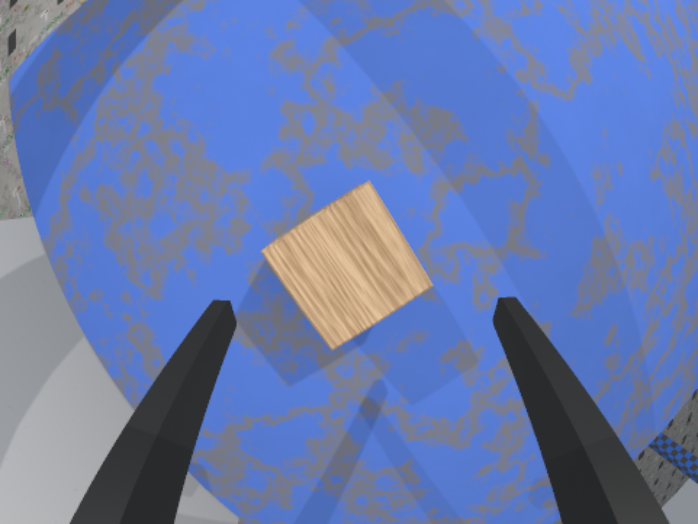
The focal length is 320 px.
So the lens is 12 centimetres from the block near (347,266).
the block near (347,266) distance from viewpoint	12 centimetres
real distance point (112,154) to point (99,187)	2 centimetres
